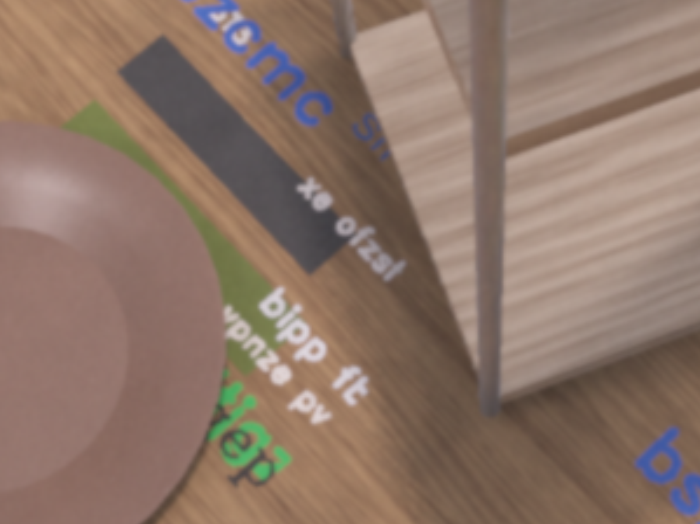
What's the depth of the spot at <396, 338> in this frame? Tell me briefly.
About 0.826 m.
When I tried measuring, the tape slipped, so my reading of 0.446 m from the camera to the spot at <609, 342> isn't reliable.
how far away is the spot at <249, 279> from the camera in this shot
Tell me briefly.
Its depth is about 0.841 m.
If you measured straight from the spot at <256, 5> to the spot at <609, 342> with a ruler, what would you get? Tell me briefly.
It comes to 0.251 m.
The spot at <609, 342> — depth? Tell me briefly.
0.801 m or so.
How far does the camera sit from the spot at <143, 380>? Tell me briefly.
About 0.822 m from the camera.
